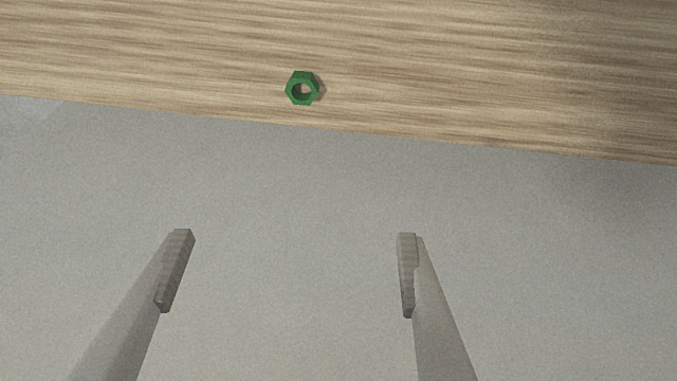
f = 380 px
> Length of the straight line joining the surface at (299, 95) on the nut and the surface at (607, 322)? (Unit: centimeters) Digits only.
34.6
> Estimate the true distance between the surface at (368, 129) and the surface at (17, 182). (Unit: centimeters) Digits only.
40.8
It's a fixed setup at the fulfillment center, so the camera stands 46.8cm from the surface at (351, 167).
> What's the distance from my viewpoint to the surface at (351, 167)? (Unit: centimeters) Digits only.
46.8
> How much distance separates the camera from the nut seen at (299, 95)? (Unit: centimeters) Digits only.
21.1
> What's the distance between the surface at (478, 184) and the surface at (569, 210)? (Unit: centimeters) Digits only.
10.6
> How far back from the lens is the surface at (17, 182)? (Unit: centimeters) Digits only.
40.8
